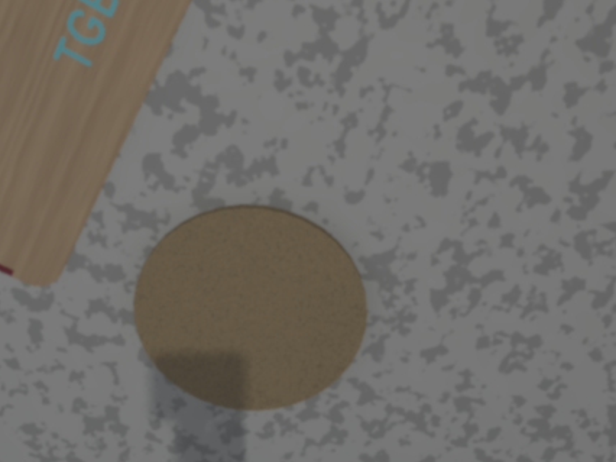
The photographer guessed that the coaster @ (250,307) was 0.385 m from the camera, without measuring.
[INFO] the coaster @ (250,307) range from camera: 0.291 m
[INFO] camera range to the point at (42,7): 0.244 m
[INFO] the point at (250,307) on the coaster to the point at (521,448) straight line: 0.147 m
